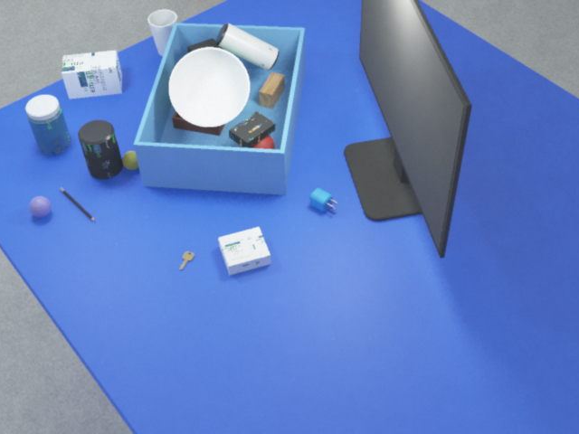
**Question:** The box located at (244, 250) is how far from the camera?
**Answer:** 1.57 metres.

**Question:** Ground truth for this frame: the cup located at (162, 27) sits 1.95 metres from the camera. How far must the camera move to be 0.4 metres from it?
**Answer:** 1.55 metres.

